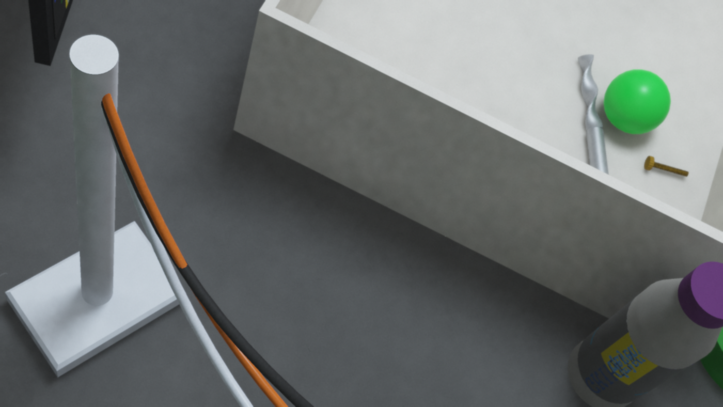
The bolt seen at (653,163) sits 0.675 m from the camera.
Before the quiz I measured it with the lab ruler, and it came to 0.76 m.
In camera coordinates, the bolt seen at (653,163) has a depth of 0.76 m.
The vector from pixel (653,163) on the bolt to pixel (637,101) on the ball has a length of 0.051 m.
